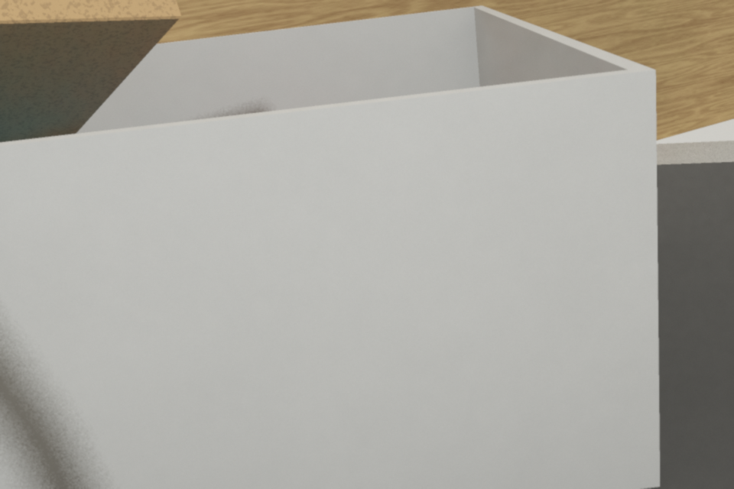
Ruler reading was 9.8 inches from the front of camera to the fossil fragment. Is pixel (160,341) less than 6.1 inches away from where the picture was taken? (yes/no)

no

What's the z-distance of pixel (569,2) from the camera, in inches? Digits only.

161

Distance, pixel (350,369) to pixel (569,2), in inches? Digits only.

162.5

